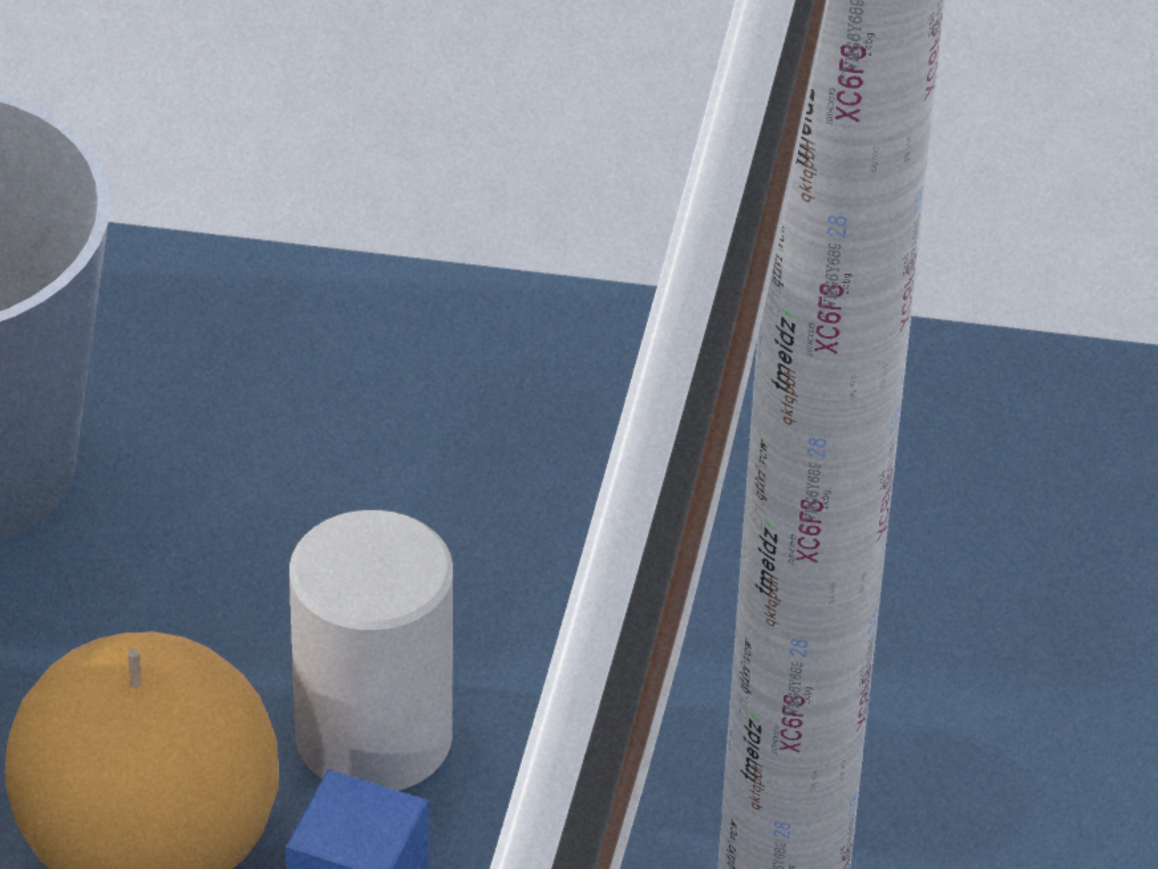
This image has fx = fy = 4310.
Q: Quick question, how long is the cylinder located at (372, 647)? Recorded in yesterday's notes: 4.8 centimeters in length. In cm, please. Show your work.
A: Real size ≈ 4.8 cm (given)
No estimate is needed, so the answer is 4.8 cm.
